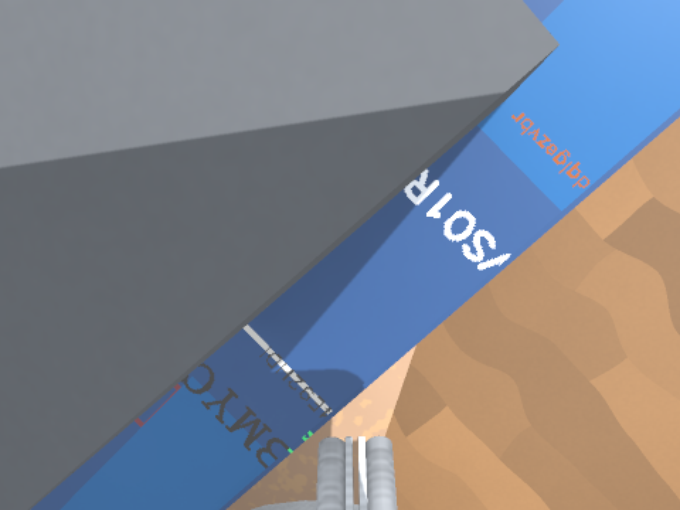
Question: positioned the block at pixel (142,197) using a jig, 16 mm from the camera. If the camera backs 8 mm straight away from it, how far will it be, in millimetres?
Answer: That comes to 24 mm.

